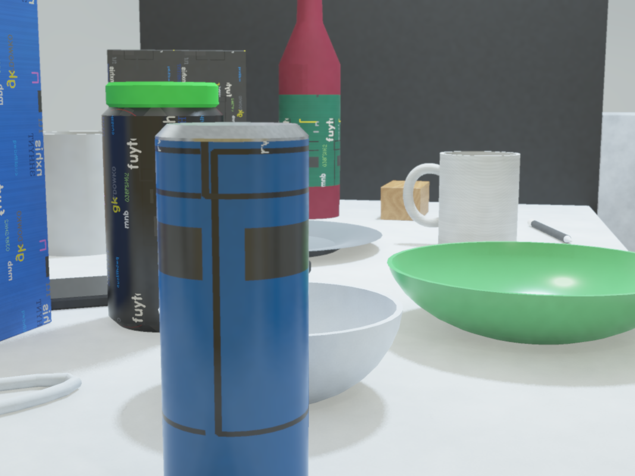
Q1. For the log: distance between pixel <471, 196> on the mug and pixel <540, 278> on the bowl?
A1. About 0.217 metres apart.

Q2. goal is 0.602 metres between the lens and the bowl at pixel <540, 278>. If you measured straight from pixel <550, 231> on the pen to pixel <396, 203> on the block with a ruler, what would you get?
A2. That's roughly 0.199 metres.

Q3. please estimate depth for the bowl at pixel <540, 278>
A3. 0.624 metres, roughly.

